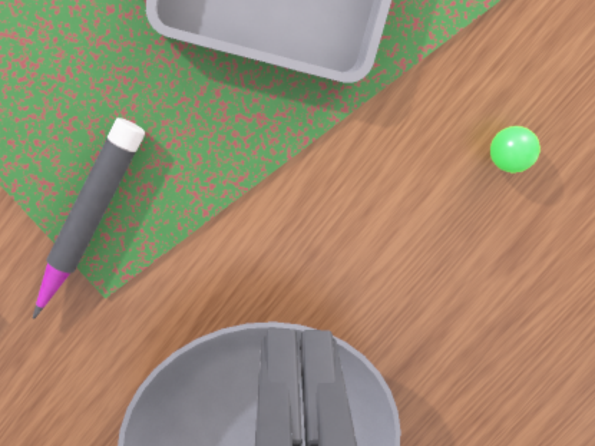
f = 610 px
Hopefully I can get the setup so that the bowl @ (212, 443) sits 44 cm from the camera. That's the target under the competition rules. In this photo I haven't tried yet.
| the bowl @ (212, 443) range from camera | 38.8 cm |
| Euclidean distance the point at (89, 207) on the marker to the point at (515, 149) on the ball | 23.4 cm |
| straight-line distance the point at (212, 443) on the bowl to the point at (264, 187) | 17 cm |
